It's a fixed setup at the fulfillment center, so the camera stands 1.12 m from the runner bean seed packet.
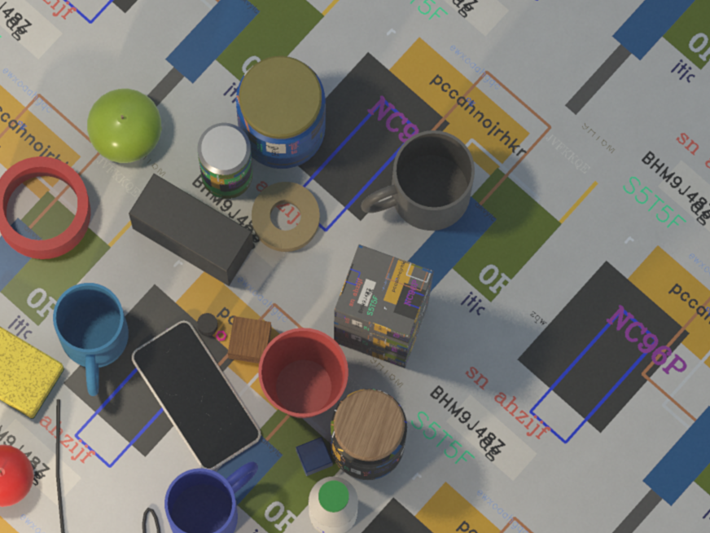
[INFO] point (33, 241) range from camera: 3.95 m.
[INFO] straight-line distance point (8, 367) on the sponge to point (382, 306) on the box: 0.42 m.
